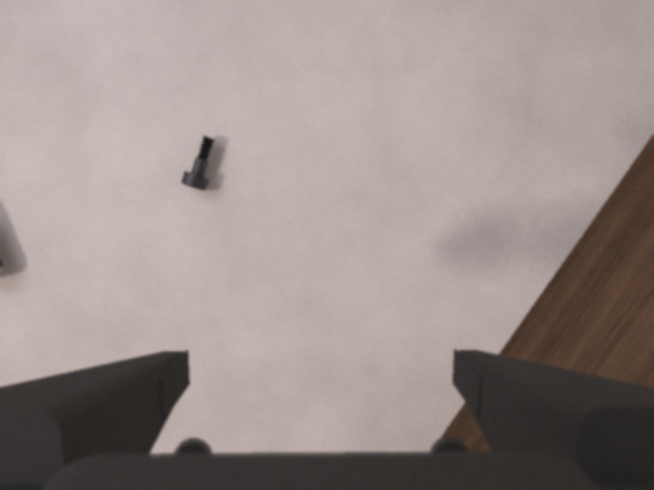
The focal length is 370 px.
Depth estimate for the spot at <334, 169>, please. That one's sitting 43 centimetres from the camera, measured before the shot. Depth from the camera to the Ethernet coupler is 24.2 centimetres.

43 centimetres

